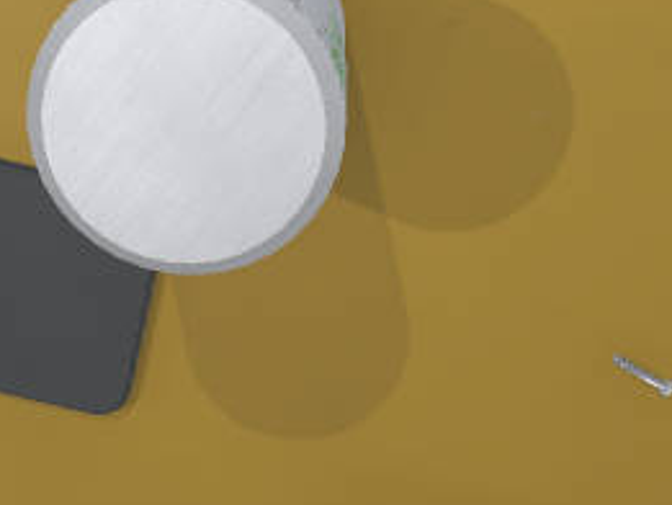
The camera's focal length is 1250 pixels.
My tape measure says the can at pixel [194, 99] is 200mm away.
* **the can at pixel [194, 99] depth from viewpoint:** 200mm
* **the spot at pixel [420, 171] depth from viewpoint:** 305mm
